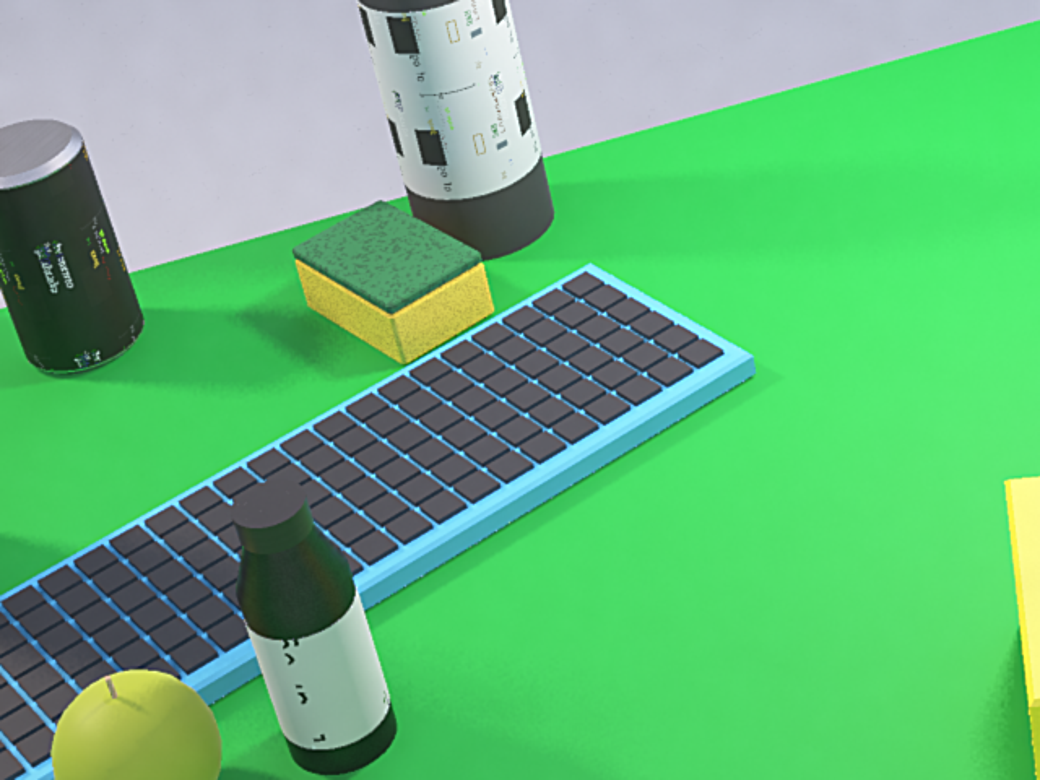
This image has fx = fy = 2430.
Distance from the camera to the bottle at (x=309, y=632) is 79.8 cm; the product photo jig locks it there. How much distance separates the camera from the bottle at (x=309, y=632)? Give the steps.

Distance from the camera ≈ 79.8 cm (as stated)
No estimate is needed, so the answer is 79.8 cm.
